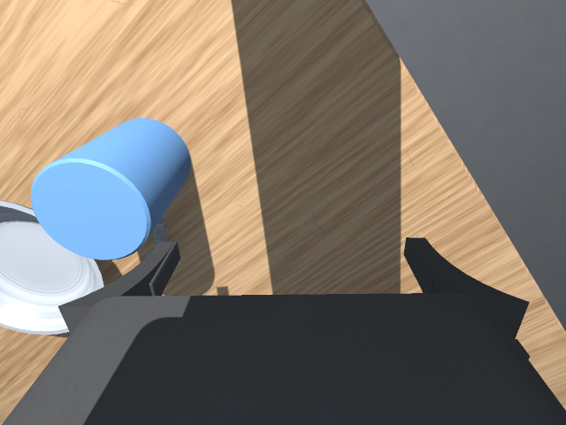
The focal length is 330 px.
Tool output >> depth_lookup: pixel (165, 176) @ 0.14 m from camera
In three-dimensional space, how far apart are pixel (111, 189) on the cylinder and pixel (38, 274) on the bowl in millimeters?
roughly 140 mm
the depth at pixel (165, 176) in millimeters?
140 mm
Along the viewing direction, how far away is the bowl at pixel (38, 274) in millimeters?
roughly 208 mm
